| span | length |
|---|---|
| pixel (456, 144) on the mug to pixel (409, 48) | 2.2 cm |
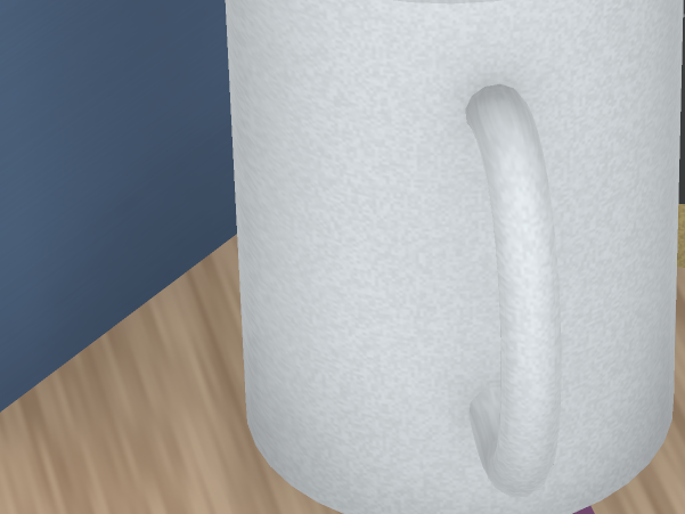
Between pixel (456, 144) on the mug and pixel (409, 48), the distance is 2.2 cm.
